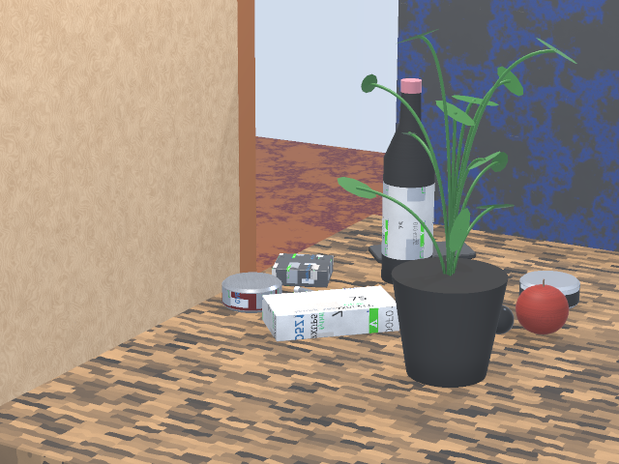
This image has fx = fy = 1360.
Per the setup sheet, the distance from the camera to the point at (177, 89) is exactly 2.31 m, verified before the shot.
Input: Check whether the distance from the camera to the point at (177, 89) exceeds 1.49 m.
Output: Yes
